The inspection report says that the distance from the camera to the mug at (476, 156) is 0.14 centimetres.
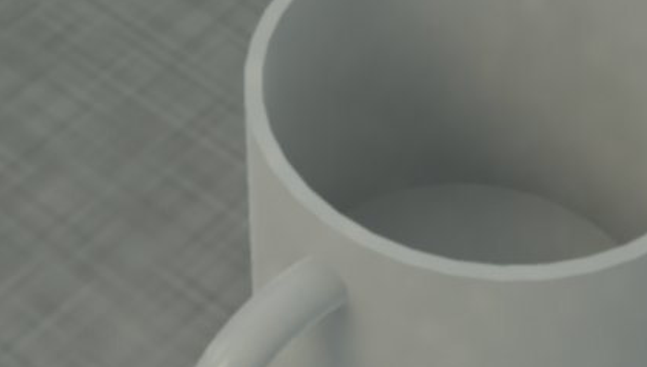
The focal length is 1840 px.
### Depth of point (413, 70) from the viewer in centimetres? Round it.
~38 centimetres.

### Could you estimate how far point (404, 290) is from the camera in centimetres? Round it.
~30 centimetres.

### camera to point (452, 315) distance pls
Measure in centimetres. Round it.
~30 centimetres.

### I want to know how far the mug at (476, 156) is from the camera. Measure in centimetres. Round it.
It looks closer to 40 centimetres, so I'd double-check that 0.14 centimetres.

